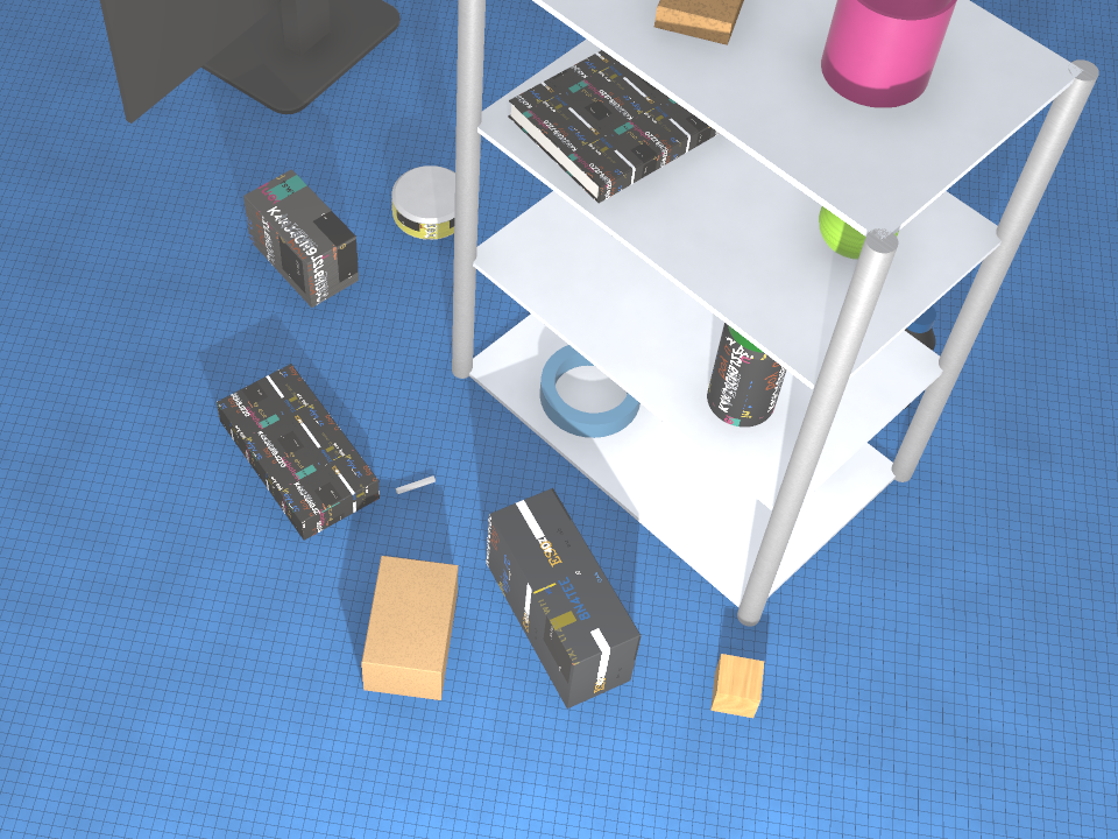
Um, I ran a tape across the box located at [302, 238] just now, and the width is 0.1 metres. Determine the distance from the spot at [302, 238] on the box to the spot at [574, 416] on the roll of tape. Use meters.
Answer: 0.39 metres
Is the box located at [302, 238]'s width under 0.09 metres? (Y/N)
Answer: N
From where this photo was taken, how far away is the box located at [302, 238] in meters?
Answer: 1.93 metres
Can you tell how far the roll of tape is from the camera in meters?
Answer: 1.85 metres
